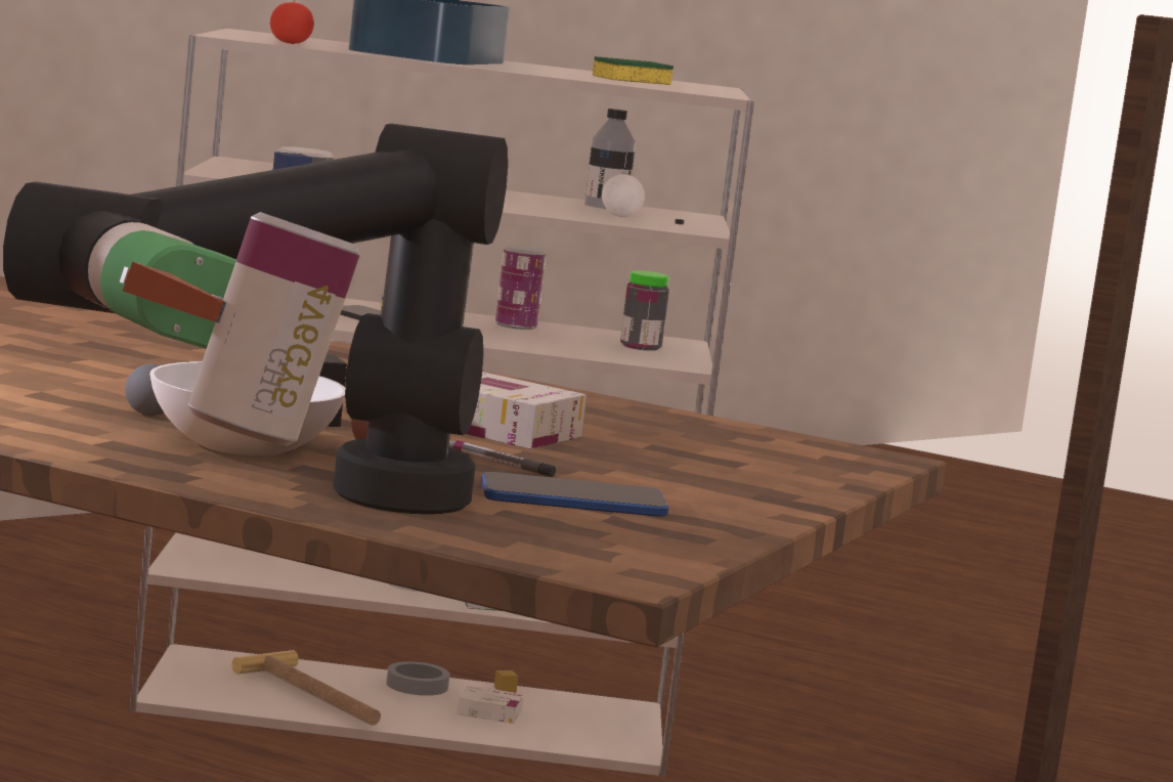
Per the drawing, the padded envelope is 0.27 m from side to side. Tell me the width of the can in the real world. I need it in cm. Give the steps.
Distance from the camera: about 141.1 cm
Edges: (222, 313), (328, 349)
Apparent size = sqrt((328 - 222)^2 + (349 - 313)^2) = 112 px
Focal length: about 2480 px
Actual size = distance from the camera * apparent size / focal length = 141.1 * 112 / 2480 = 6.4 cm
